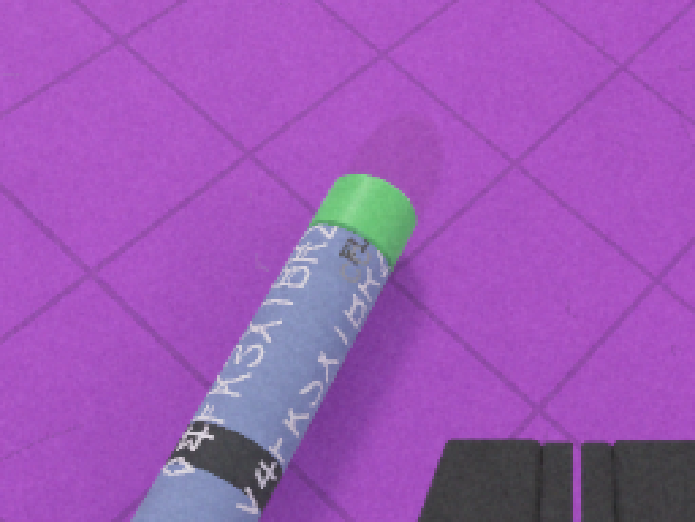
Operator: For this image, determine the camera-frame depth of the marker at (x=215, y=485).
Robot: 18.6 cm
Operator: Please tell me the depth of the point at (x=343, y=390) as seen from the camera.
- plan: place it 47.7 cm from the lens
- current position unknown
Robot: 21.1 cm
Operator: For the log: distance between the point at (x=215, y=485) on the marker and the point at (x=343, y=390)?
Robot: 3.2 cm
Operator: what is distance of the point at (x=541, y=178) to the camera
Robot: 23.4 cm
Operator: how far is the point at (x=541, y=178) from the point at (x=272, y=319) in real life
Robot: 6.3 cm
